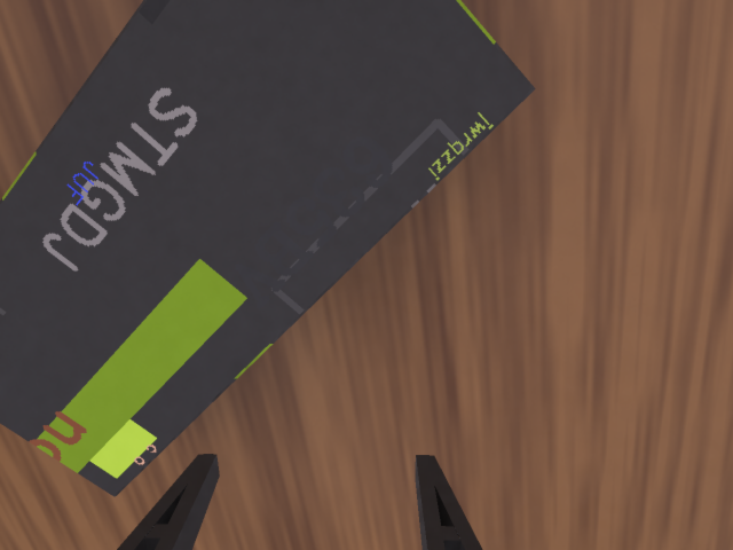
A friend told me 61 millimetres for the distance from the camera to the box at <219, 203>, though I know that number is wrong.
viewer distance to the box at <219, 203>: 112 millimetres
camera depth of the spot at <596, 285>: 157 millimetres
